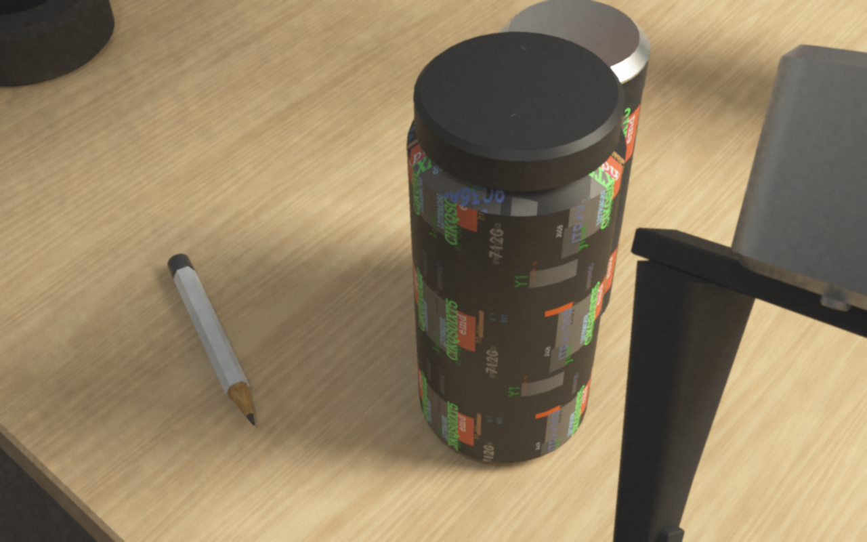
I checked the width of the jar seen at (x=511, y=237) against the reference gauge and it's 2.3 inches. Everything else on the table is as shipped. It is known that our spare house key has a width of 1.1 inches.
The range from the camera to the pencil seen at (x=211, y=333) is 15.2 inches.
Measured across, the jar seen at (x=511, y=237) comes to 2.3 inches.
